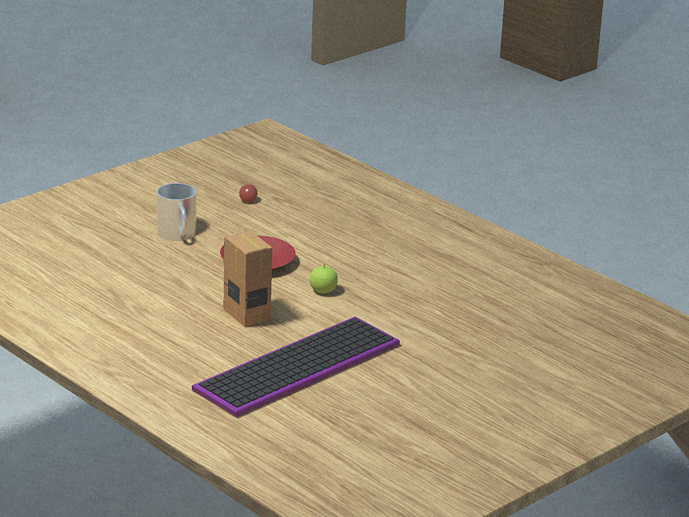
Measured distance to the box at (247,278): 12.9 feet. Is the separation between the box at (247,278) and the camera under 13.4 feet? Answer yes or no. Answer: Yes.
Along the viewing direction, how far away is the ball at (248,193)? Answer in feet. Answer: 14.6 feet.
